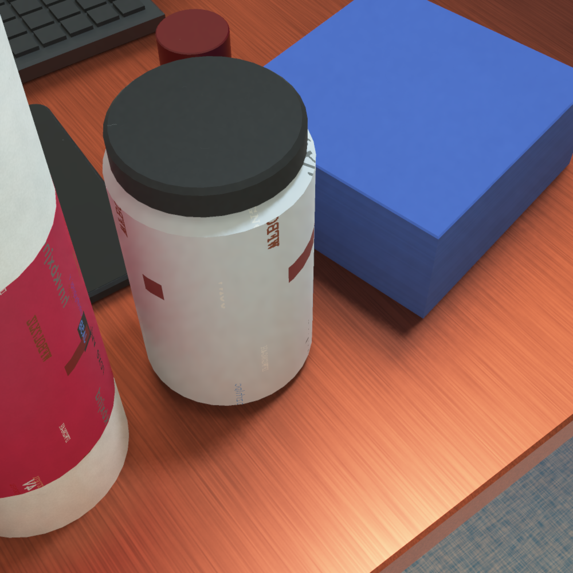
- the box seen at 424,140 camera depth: 0.436 m
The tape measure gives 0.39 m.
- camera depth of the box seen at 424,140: 0.39 m
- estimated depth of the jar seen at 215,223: 0.282 m
